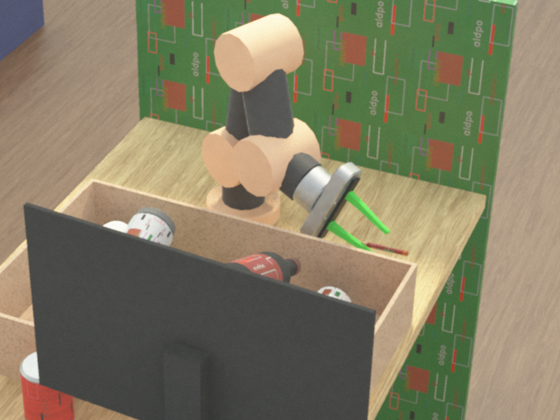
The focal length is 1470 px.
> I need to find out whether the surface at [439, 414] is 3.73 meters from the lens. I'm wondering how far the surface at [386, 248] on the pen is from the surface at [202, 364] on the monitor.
0.6 meters
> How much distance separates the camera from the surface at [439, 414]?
3.09 meters
